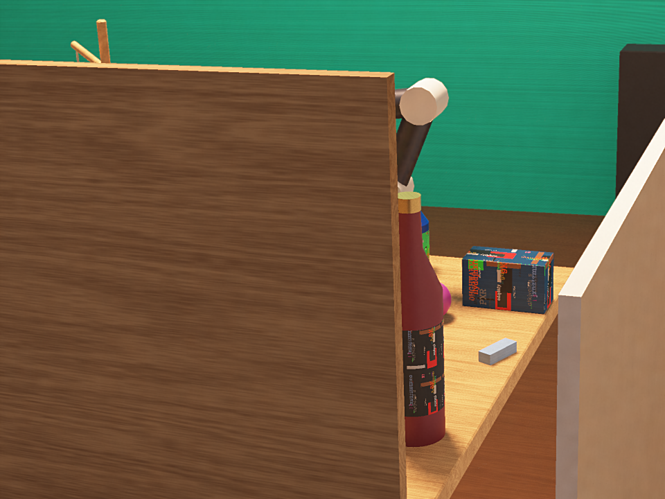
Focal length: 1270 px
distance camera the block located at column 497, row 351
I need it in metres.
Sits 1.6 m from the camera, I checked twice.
1.6 m.
